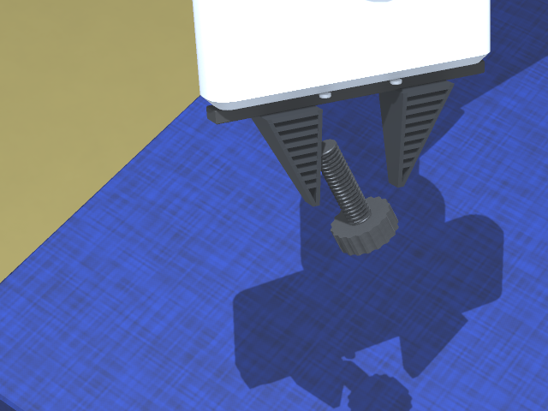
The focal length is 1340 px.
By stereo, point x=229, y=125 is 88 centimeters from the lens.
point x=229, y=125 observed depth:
88 centimeters
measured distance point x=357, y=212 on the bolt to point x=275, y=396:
19.6 centimeters
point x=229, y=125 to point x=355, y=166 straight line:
8.9 centimeters
